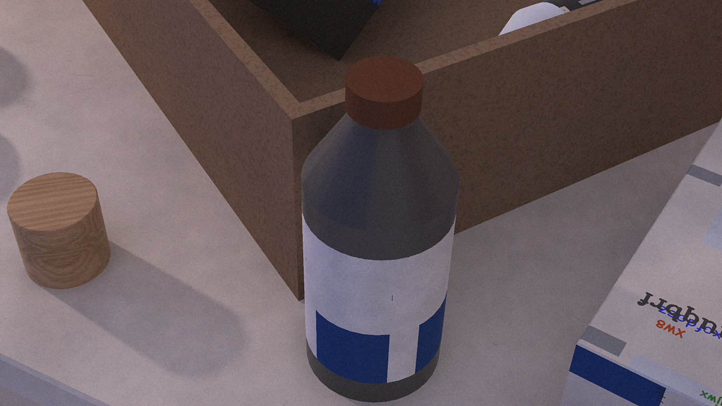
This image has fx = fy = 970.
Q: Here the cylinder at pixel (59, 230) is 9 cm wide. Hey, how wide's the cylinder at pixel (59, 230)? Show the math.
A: Physical span = 9.0 cm (given)
Answer: 9.0 cm
